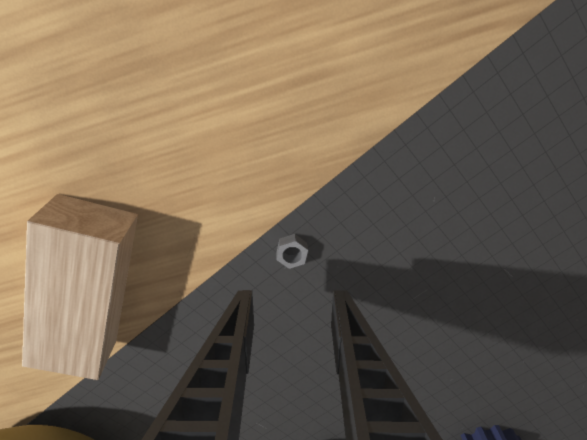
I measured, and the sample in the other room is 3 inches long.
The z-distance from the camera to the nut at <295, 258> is 7 inches.
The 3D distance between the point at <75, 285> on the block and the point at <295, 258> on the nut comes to 4 inches.
